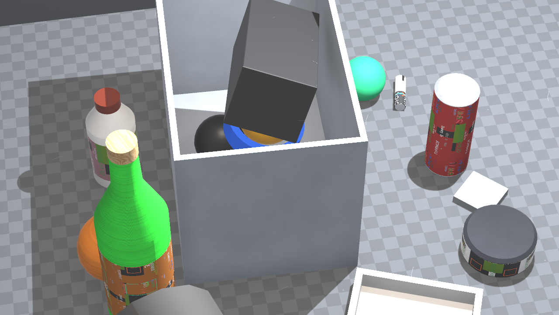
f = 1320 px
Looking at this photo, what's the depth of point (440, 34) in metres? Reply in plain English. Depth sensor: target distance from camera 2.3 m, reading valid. 2.3 m.
